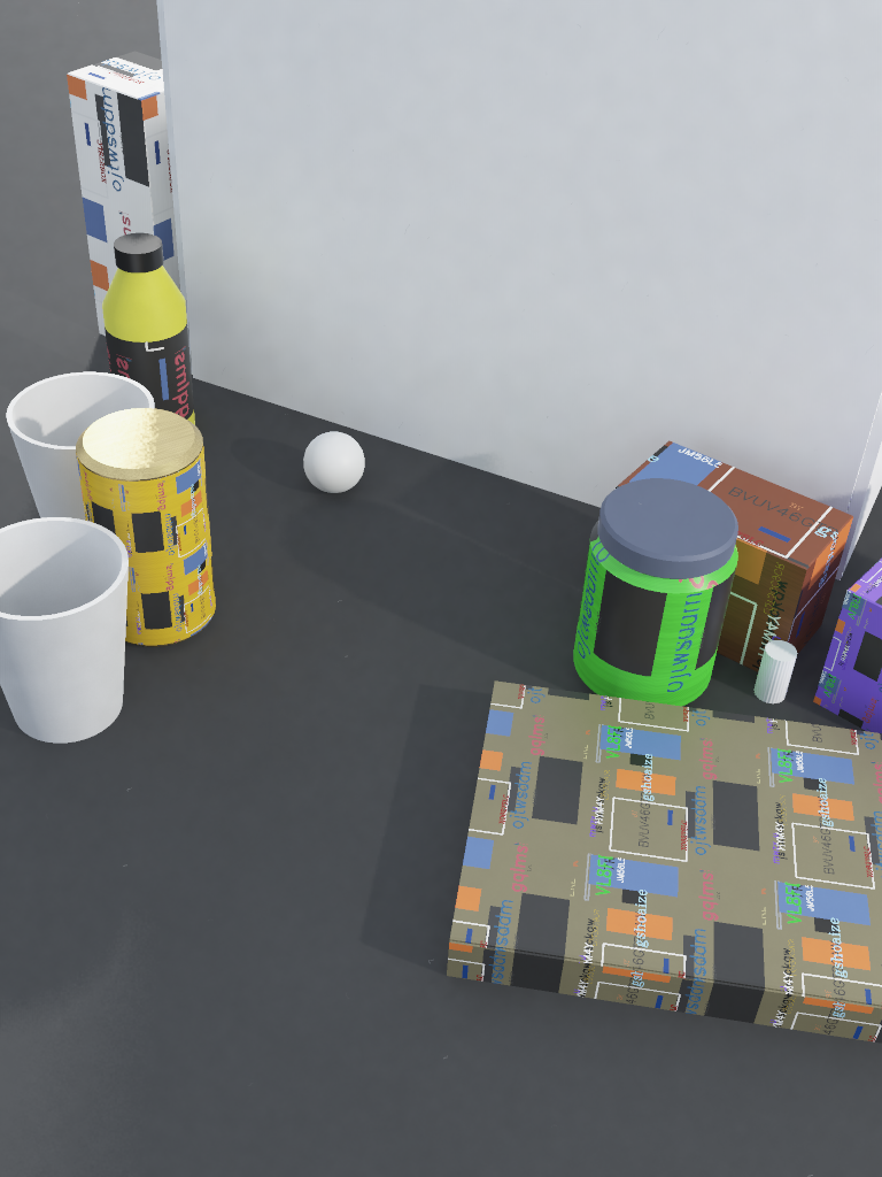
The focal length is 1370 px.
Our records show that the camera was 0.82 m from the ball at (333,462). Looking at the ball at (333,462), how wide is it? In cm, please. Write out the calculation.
Distance from the camera = 82.0 cm, as given
Opposite edges: (306, 471), (362, 453)
Apparent span = sqrt((362 - 306)^2 + (471 - 453)^2) = 59 px
True span = distance from the camera * apparent span / focal length = 82.0 * 59 / 1370 = 3.5 cm
